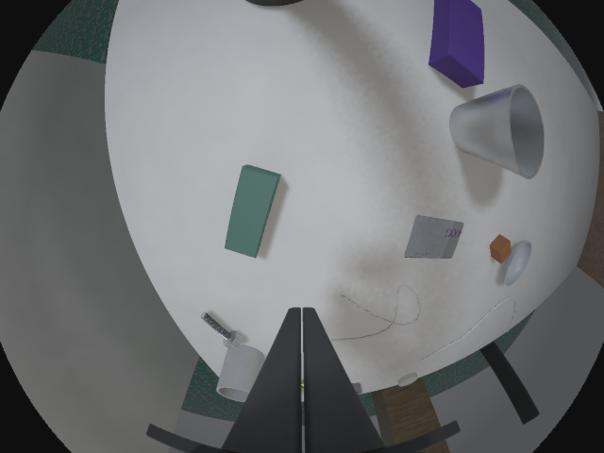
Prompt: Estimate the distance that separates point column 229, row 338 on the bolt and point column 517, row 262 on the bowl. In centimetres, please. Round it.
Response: Approximately 54 cm.

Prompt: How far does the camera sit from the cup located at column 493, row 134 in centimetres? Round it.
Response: Approximately 10 cm.

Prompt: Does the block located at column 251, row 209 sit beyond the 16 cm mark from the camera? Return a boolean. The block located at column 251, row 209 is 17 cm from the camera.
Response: True.

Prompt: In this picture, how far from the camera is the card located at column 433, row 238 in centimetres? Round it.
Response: Approximately 21 cm.

